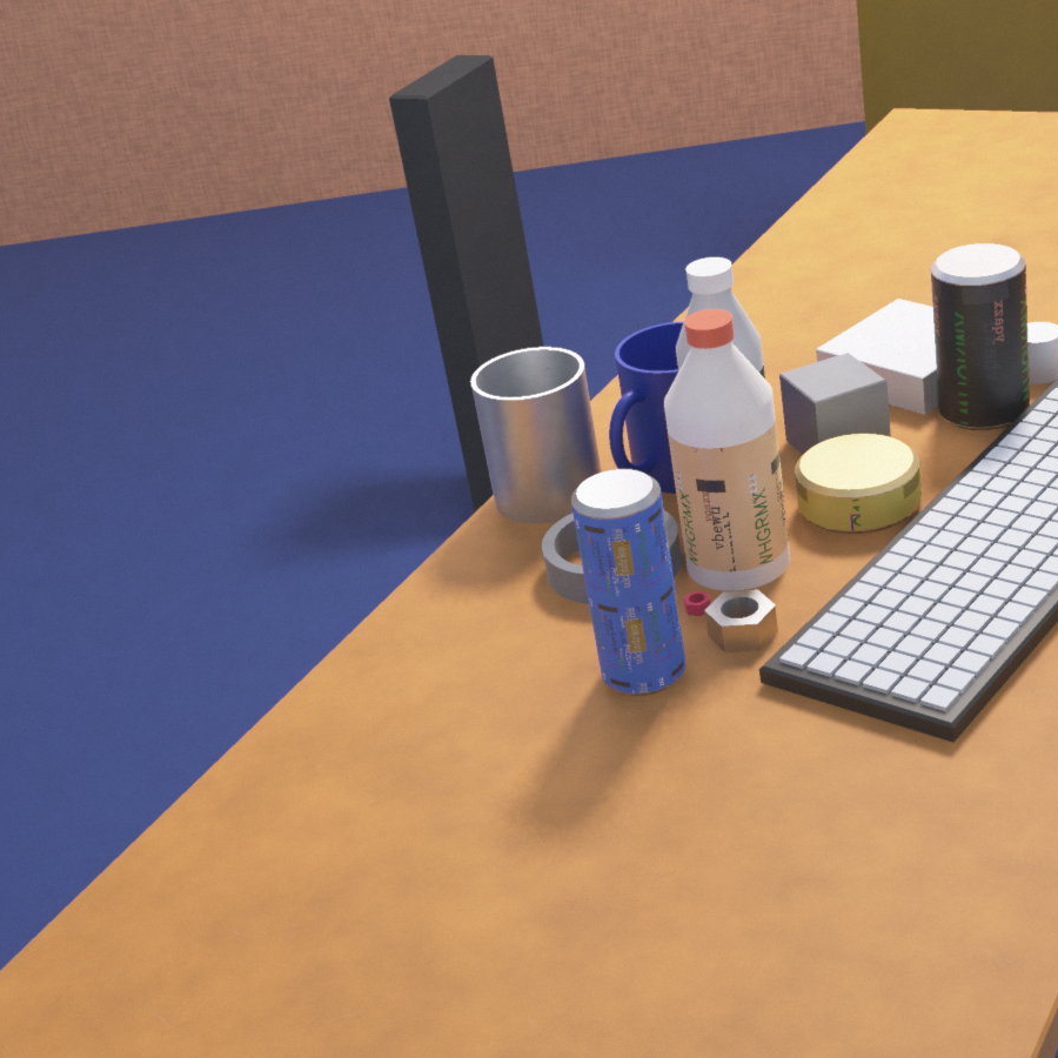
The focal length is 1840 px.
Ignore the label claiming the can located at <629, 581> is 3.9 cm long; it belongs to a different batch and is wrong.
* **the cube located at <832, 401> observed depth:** 130.2 cm
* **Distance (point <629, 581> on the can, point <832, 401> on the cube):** 29.6 cm
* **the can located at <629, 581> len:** 14 cm
